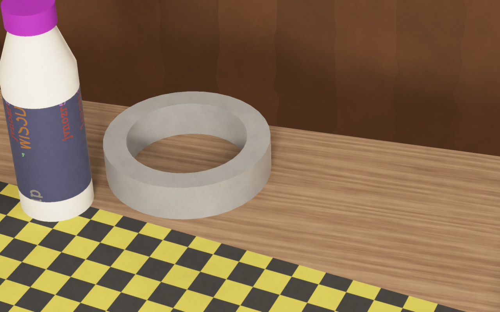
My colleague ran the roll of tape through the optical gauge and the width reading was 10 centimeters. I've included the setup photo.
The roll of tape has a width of 10 centimeters.
